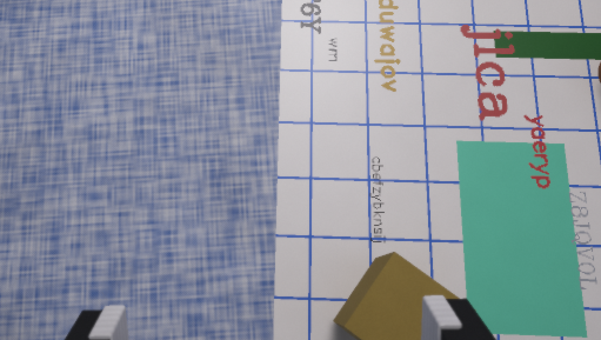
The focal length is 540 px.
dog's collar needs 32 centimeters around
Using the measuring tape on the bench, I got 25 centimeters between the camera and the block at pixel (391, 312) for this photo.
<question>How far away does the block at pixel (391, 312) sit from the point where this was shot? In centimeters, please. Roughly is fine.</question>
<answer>25</answer>
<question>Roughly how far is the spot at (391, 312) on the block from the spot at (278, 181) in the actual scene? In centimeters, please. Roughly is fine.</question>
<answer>10</answer>
